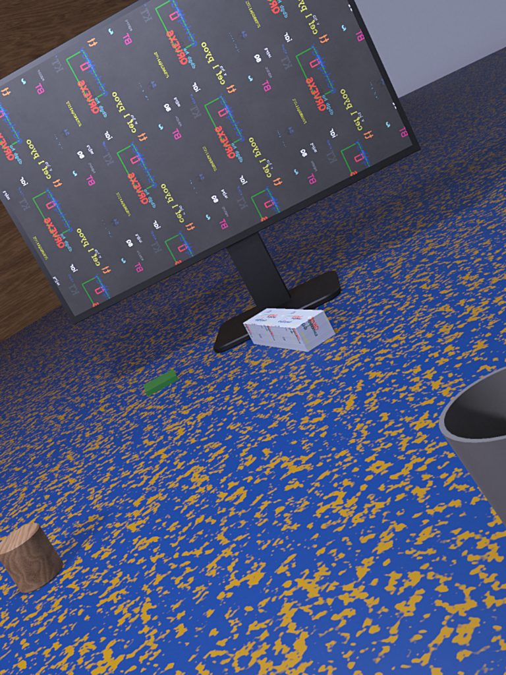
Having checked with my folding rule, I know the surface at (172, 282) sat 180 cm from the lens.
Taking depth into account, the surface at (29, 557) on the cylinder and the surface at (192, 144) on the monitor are 55.4 cm apart.
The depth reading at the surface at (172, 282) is 180 cm.
